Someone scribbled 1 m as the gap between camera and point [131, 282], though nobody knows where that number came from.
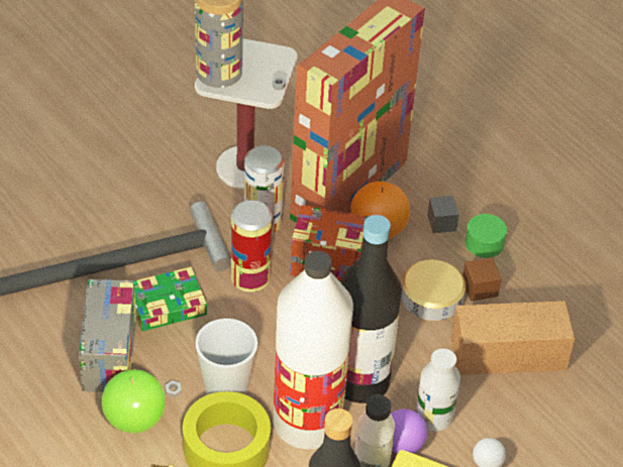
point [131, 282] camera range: 2.12 m
